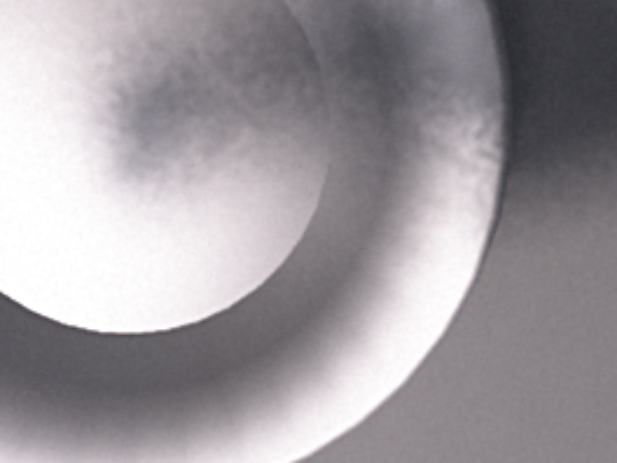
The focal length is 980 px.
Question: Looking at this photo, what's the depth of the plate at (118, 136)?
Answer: Approximately 25.1 centimetres.

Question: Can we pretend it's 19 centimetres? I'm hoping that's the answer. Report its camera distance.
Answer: Approximately 25.1 centimetres.

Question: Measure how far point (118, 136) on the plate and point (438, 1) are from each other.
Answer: Approximately 8.5 centimetres.

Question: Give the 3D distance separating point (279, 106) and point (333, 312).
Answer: Approximately 5.6 centimetres.

